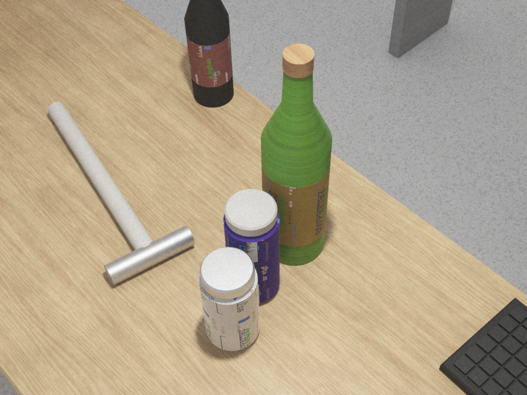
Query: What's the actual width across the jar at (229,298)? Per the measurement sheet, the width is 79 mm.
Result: 79 mm
